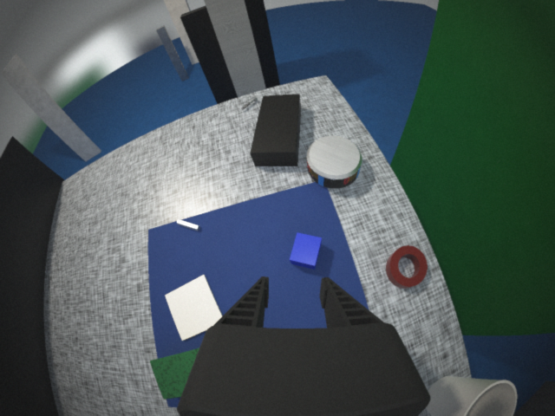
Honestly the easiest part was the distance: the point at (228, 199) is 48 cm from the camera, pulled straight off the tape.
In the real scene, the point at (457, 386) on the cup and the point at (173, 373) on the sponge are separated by 45 cm, point to point.
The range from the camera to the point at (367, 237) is 40 cm.
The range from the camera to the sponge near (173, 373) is 30 cm.
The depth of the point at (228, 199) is 48 cm.
